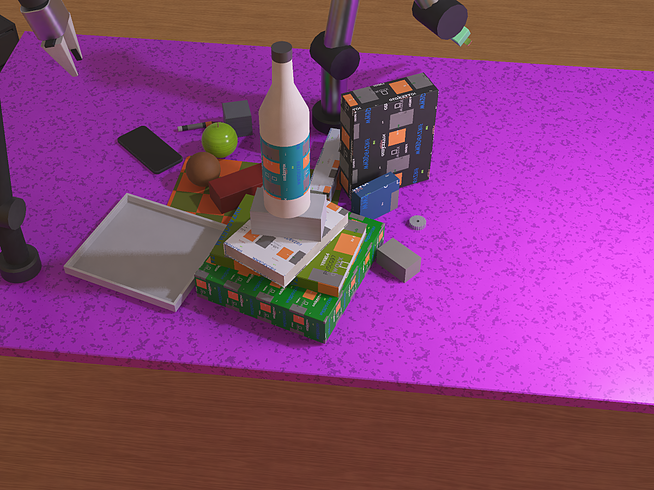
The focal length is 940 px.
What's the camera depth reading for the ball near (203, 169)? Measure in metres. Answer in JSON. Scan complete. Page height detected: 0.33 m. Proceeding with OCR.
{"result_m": 1.76}
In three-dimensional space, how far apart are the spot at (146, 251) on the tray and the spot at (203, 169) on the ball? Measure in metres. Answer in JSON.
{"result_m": 0.2}
